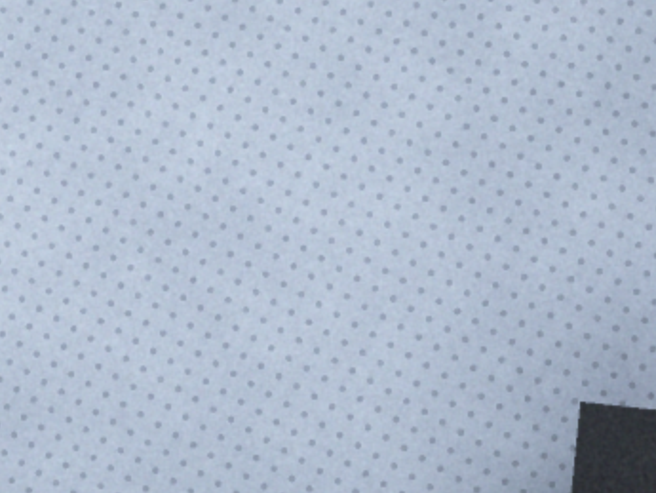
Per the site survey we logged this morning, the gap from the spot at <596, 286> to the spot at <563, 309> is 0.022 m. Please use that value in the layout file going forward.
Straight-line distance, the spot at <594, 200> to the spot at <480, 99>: 0.086 m.
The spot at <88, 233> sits 0.329 m from the camera.
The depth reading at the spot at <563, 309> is 0.272 m.
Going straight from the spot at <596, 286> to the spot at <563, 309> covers 0.022 m.
